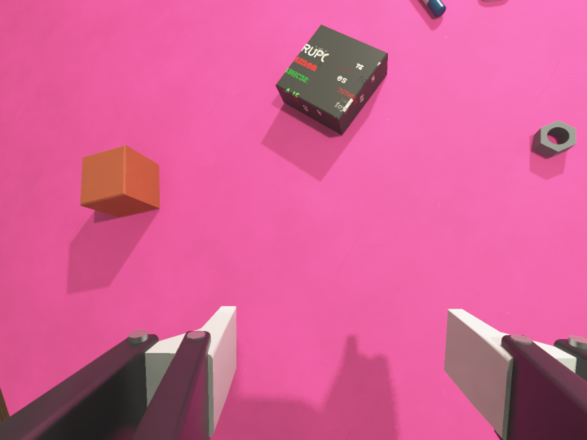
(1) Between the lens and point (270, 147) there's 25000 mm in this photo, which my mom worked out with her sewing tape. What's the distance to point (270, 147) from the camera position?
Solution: It looks closer to 269 mm, so I'd double-check that 25000 mm.
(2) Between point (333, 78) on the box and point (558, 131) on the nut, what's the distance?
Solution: ~157 mm.
